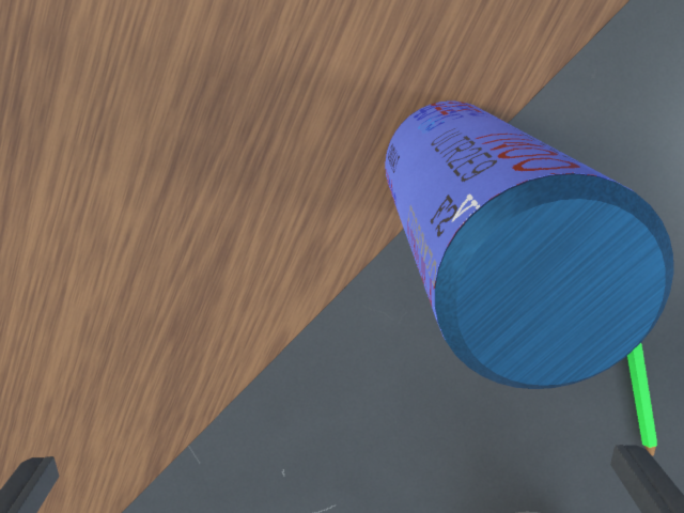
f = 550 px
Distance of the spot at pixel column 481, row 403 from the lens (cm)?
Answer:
~29.3 centimetres
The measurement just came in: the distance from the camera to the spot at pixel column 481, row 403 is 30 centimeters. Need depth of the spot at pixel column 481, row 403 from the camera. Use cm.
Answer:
30 centimetres
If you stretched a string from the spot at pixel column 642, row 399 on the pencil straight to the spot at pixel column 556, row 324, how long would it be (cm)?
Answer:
~21 centimetres
